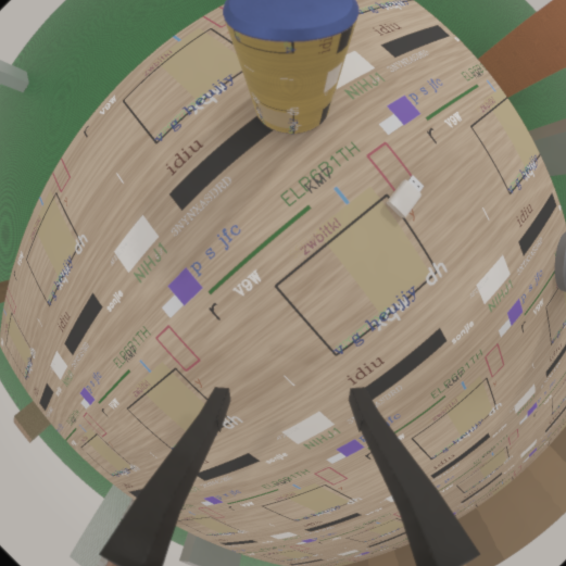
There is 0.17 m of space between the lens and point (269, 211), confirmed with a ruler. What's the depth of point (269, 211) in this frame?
0.17 m.

